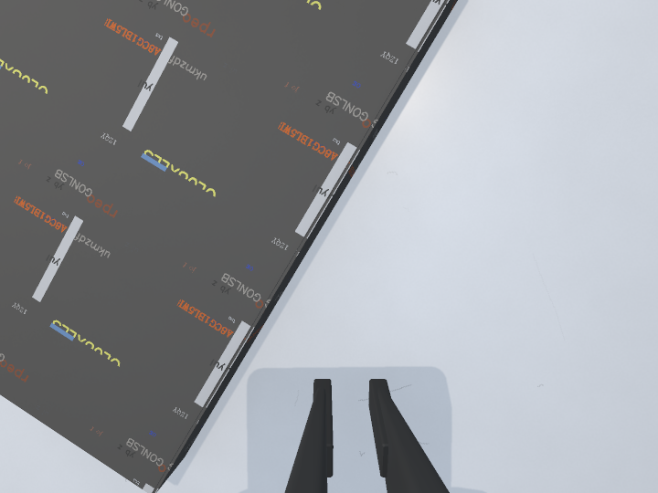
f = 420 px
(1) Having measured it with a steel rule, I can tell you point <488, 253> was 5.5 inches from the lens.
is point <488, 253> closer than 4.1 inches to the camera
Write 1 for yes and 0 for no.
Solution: 0
